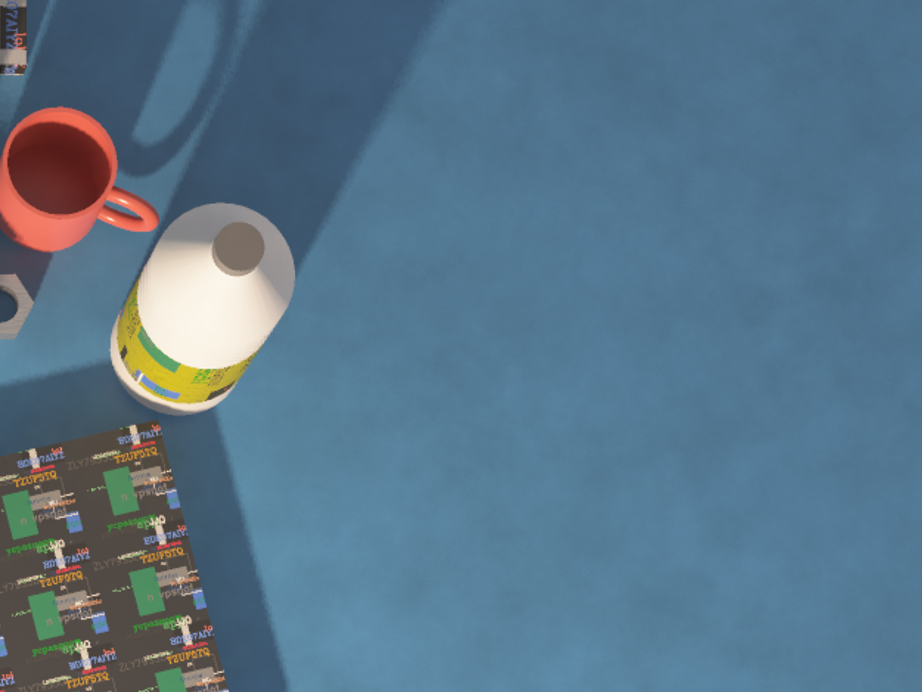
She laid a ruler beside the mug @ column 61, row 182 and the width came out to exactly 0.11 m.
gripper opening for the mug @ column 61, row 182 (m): 0.11
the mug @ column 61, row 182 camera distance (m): 5.13
